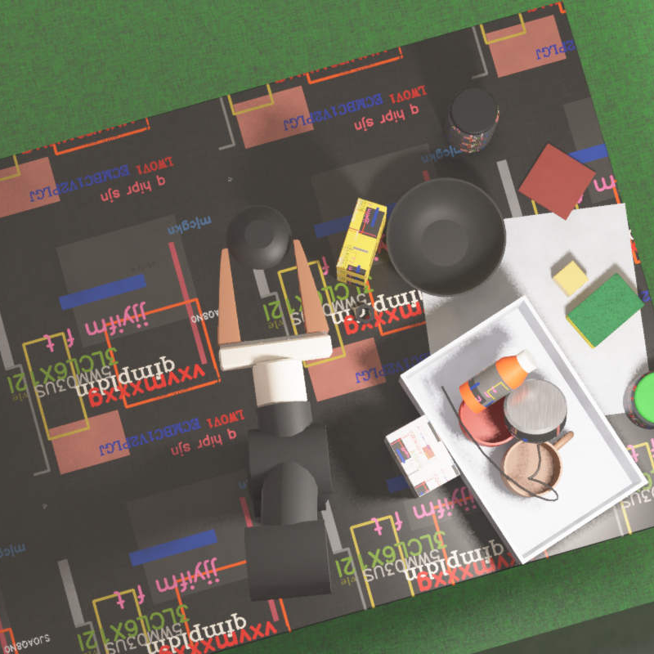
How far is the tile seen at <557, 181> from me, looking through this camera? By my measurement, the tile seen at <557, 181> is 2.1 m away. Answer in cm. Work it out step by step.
Distance ≈ 210.0 cm (from the question)
No estimate is needed, so the answer is 210.0 cm.
